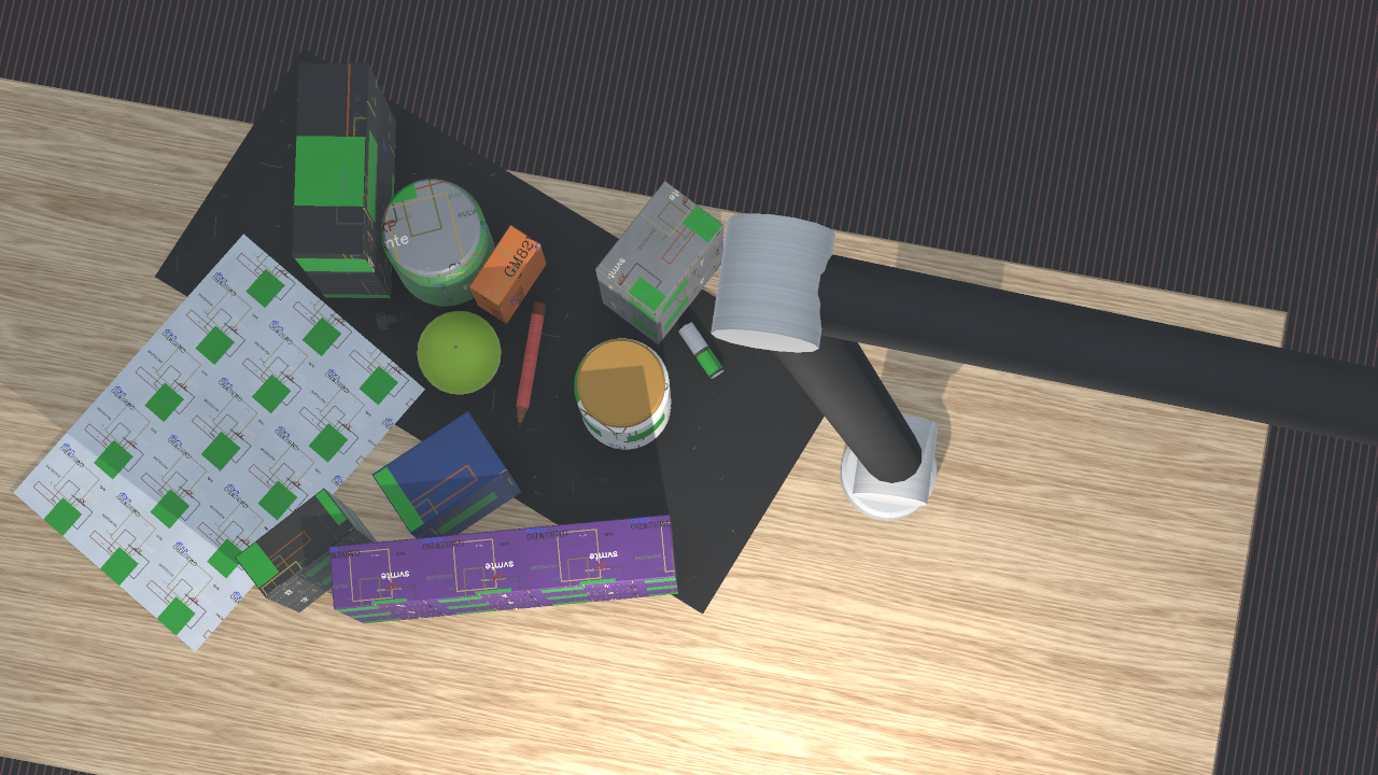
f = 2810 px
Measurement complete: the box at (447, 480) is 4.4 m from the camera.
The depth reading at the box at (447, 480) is 4.4 m.
